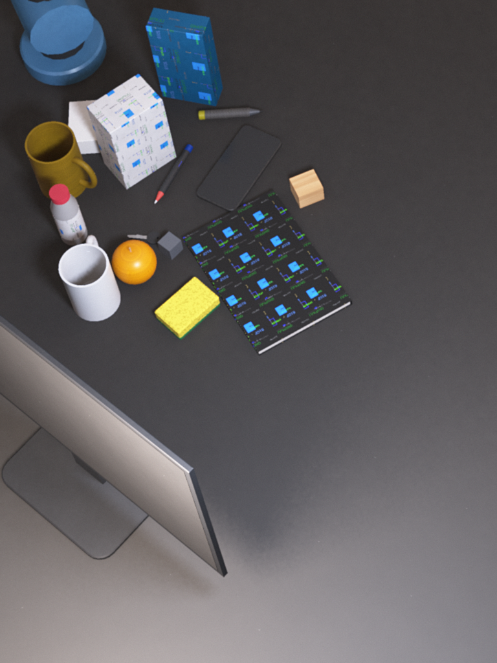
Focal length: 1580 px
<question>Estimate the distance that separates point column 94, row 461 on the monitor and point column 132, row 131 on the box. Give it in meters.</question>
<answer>0.57</answer>
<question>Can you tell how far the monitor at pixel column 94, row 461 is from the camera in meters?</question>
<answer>2.15</answer>
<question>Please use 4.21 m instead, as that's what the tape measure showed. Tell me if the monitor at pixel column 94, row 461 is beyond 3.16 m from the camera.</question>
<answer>yes</answer>
